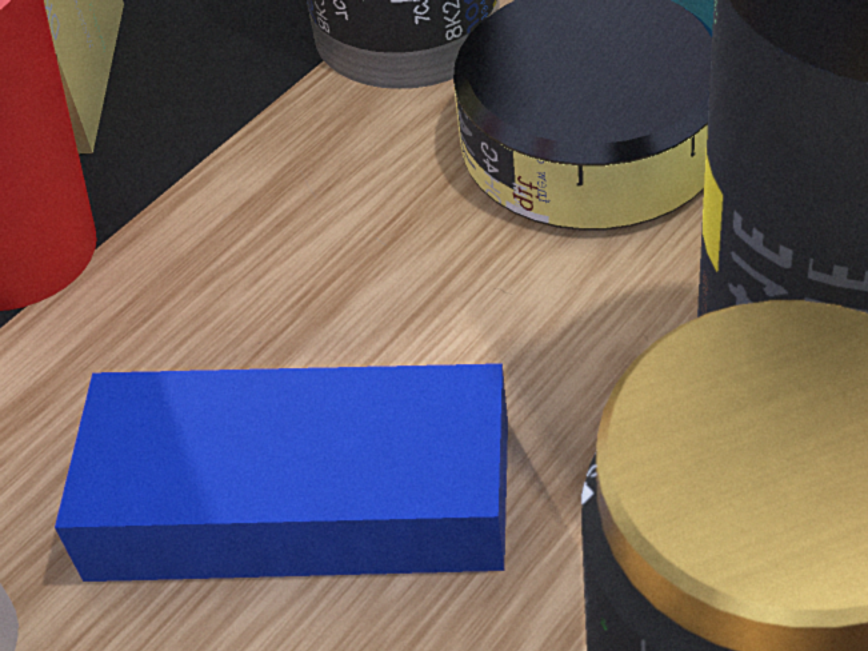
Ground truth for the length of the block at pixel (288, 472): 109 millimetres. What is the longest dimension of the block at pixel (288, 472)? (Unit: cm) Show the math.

Physical span = 10.9 cm (from the question)
So the length is 10.9 cm.
